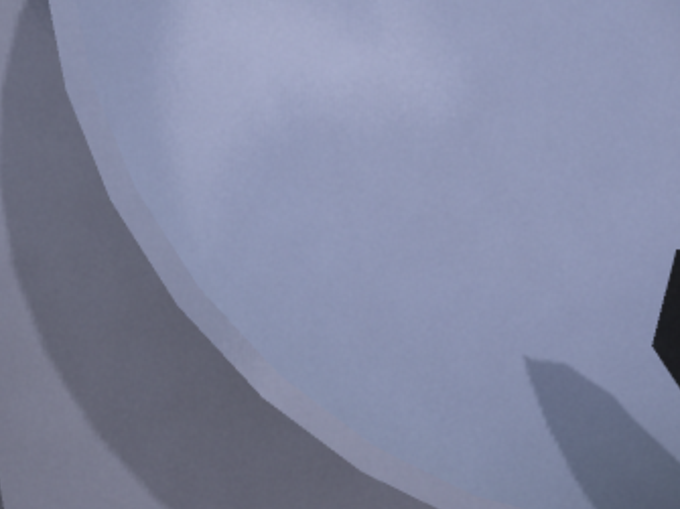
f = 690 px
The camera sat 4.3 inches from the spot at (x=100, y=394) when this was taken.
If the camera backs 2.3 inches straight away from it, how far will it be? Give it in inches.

6.6 inches

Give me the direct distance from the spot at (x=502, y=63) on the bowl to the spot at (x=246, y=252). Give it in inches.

2.8 inches

